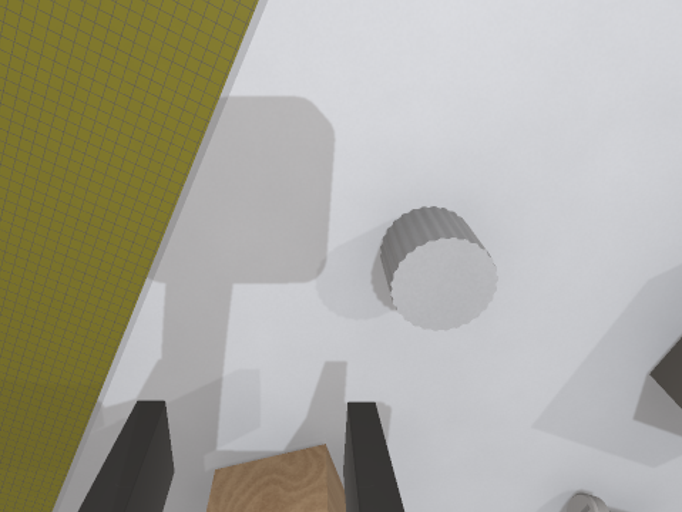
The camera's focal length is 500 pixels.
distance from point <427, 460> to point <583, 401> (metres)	0.054
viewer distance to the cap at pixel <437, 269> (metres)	0.117
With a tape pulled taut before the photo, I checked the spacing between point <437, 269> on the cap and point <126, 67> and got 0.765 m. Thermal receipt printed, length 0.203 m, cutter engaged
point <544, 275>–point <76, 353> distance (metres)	1.014
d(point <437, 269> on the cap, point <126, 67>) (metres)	0.765
